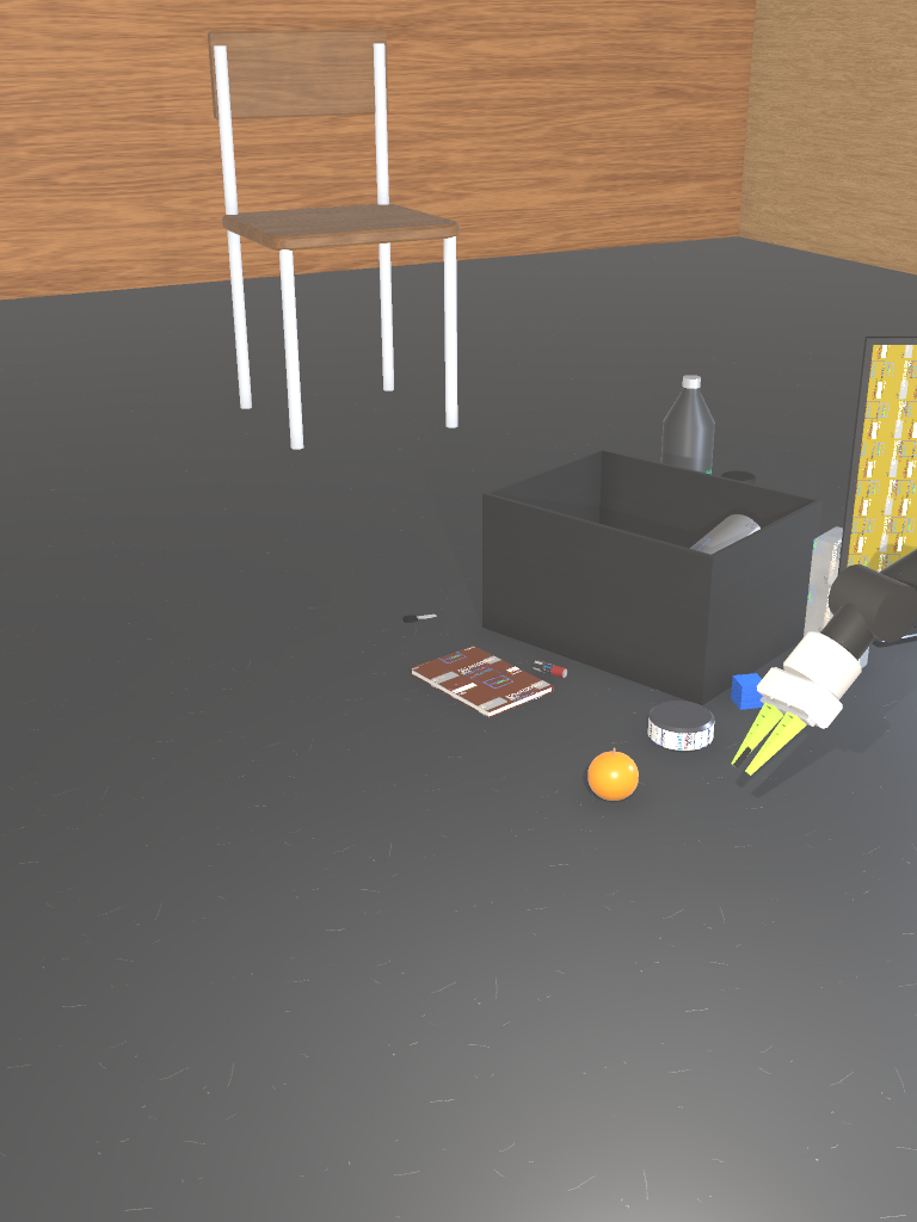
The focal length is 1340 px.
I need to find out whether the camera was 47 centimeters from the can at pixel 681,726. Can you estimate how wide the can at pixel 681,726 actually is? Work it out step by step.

Depth ~ 172.7 cm
Opposite edges: (648, 726), (713, 726)
Size in pixels = 713 - 648 = 65 px
Physical size = depth * size in pixels / focal length = 172.7 * 65 / 1340 = 8.4 cm
